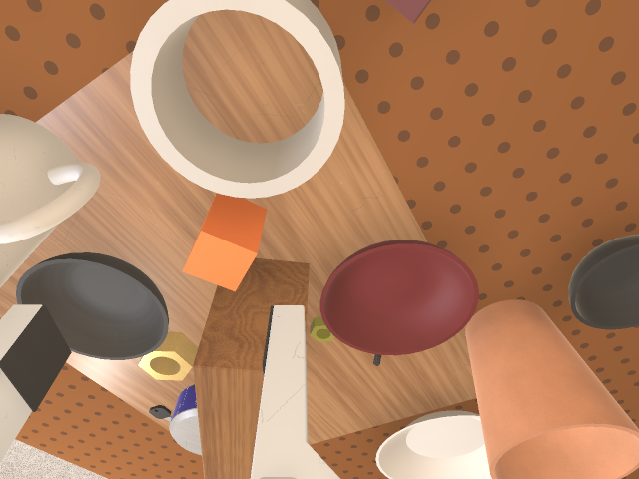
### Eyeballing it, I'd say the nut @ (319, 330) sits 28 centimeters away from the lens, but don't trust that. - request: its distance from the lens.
33.9 centimeters.

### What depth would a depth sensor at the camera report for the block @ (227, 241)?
Depth: 22.9 centimeters.

